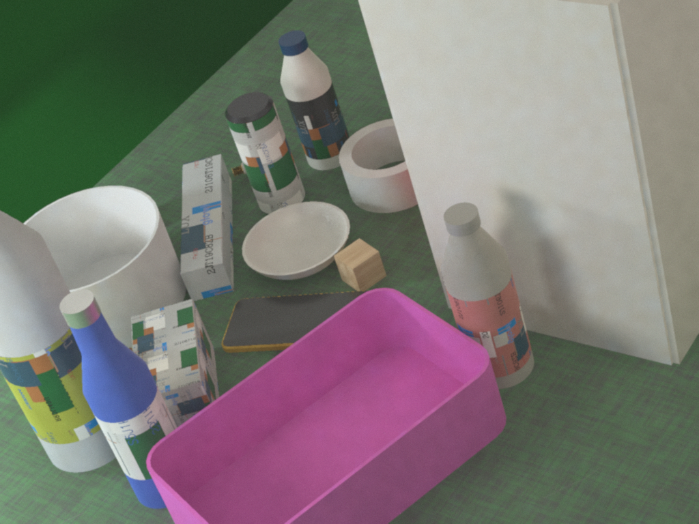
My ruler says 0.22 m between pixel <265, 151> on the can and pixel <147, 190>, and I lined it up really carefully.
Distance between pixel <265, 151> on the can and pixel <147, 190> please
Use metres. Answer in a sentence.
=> You said it's 0.22 m.
